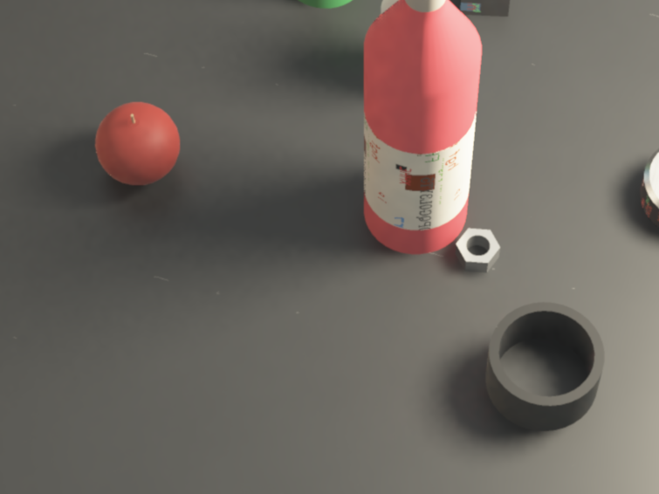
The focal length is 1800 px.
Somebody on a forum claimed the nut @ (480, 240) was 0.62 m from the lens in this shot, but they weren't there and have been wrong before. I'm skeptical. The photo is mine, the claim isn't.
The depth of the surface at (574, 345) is 1.47 m.
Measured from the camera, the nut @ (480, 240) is 1.52 m away.
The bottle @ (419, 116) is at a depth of 1.35 m.
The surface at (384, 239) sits 1.52 m from the camera.
